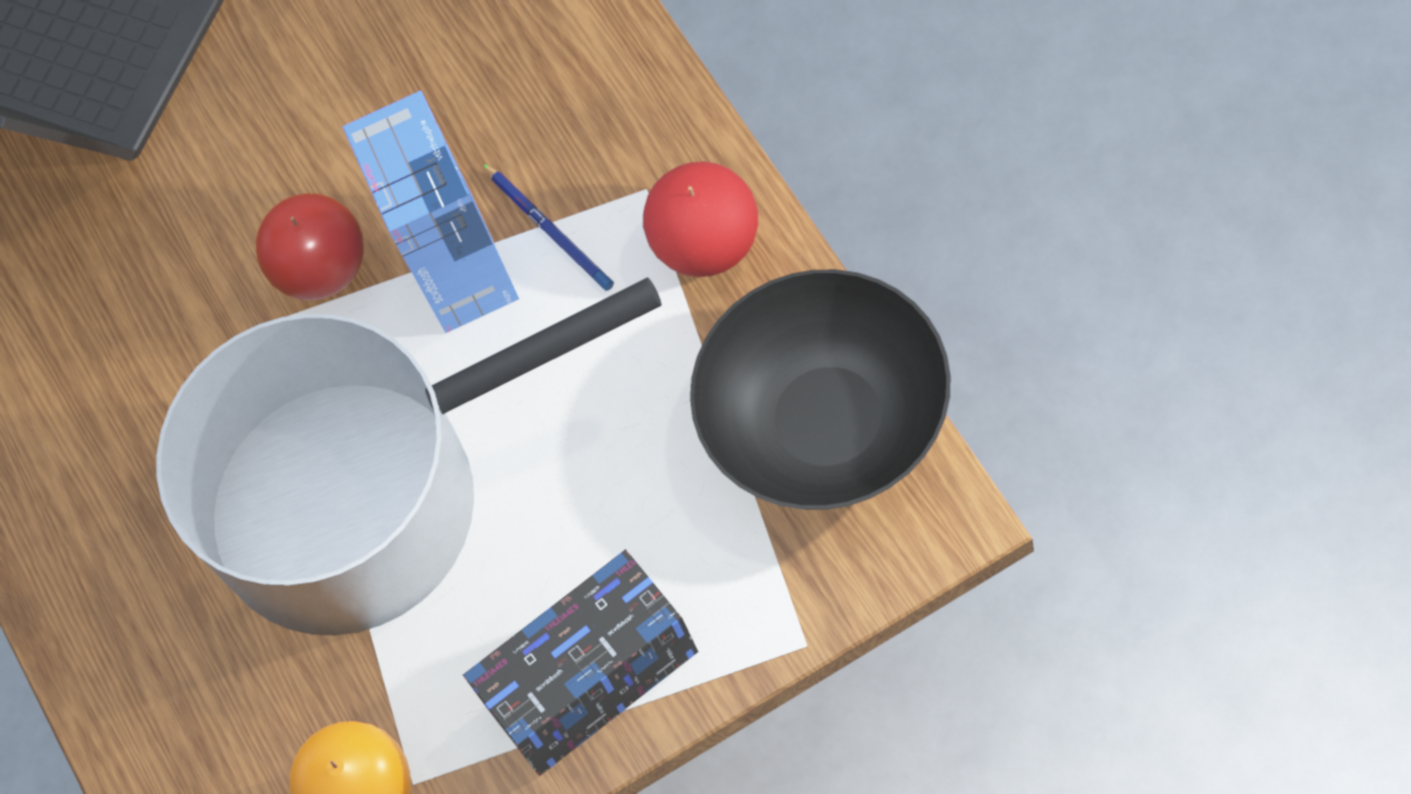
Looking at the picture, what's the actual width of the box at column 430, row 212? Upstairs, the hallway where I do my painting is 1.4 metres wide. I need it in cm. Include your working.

Depth ≈ 196.0 cm
Opposite edges: (389, 232), (470, 194)
Span in pixels = sqrt((470 - 389)^2 + (232 - 194)^2) = 89 px
Focal length ≈ 2880 px
Real span = depth * span in pixels / focal length = 196.0 * 89 / 2880 = 6.1 cm
